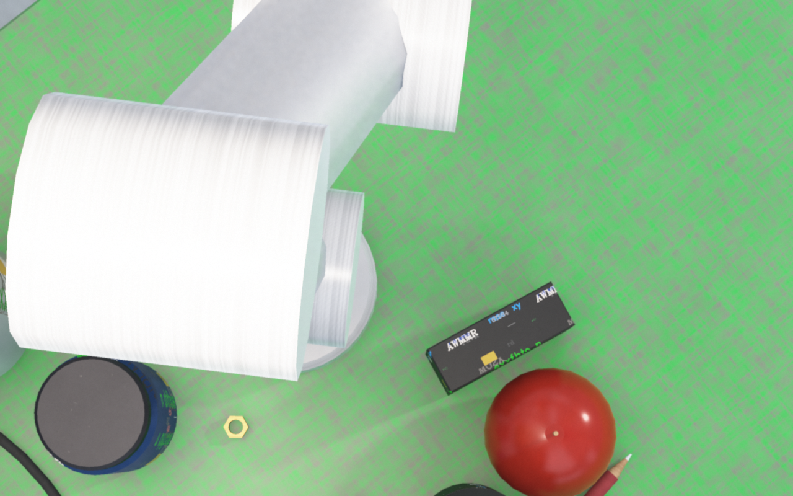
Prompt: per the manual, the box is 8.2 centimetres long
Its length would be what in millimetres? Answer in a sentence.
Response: The true length of the box, not its pixel size, is 82 mm.

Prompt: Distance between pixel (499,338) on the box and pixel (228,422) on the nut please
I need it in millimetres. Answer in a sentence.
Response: The vector from pixel (499,338) on the box to pixel (228,422) on the nut has a length of 175 mm.

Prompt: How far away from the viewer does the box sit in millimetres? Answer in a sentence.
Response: The range from the camera to the box is 1090 mm.

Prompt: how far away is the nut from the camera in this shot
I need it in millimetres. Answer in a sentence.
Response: Seen from the camera, the nut lies at a depth of 1146 mm.

